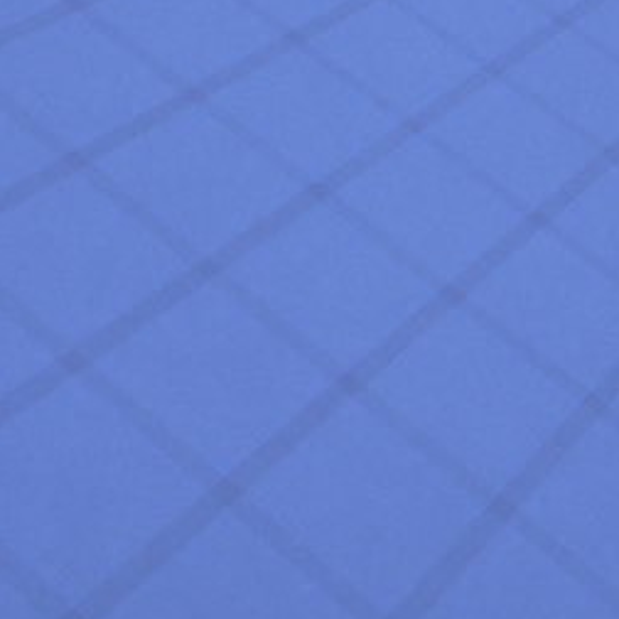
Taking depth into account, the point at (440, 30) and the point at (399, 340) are 0.111 meters apart.
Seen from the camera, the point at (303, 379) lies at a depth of 0.239 meters.
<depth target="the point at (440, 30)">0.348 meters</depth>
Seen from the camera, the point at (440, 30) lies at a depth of 0.348 meters.
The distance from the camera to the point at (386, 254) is 0.284 meters.
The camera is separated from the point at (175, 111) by 0.296 meters.
